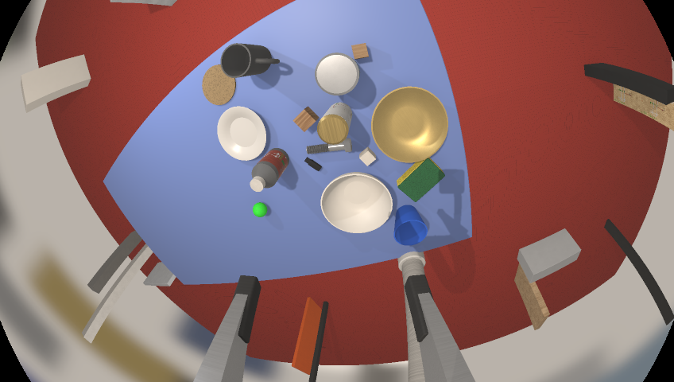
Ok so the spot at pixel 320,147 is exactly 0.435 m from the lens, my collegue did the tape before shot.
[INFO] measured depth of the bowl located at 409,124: 0.404 m
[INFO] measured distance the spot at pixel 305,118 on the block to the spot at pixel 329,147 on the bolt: 0.073 m
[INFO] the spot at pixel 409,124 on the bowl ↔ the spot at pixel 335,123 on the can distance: 0.175 m
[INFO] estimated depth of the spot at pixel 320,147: 0.435 m
